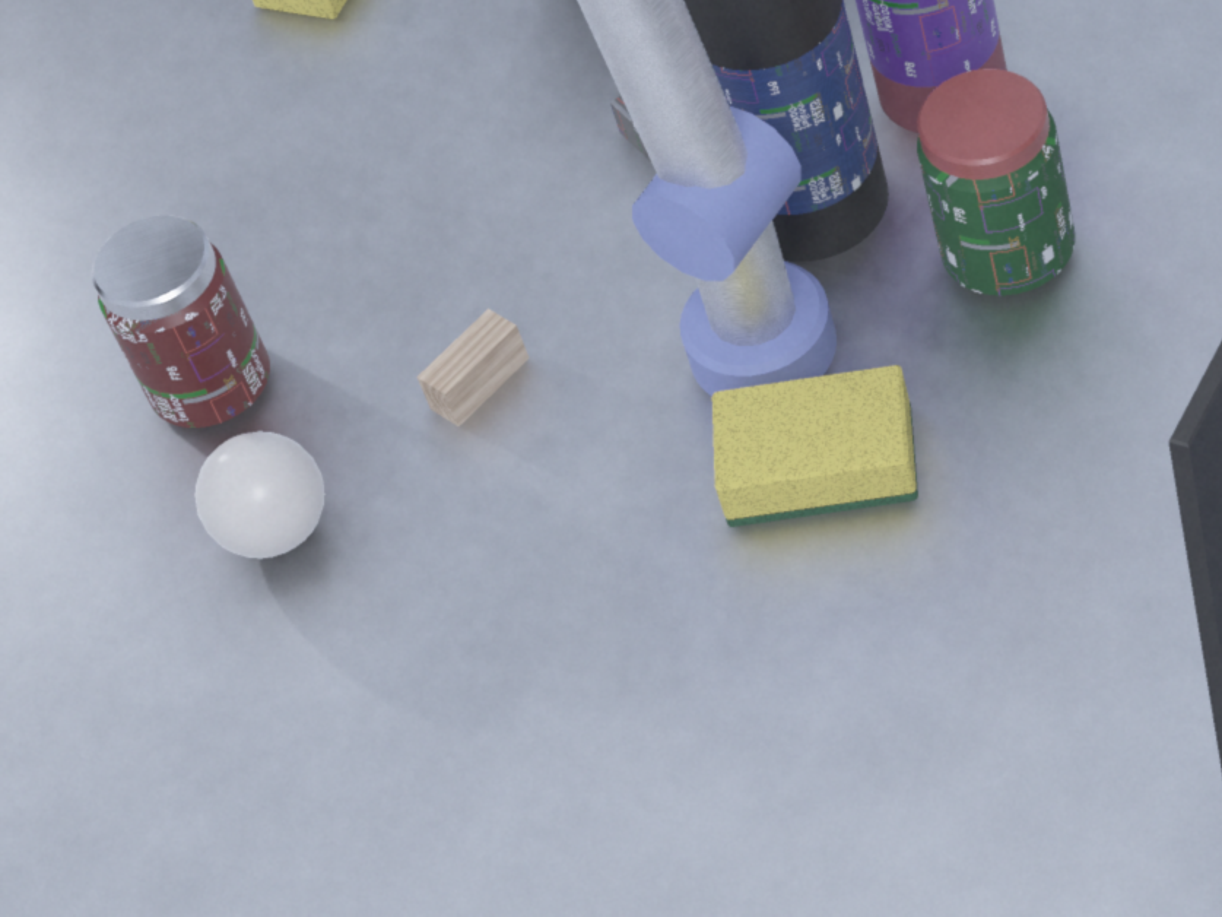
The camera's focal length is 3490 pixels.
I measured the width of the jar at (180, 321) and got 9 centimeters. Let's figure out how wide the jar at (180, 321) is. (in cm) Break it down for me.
Real size = 9.0 cm (your figure)
No estimate is needed, so the answer is 9.0 cm.
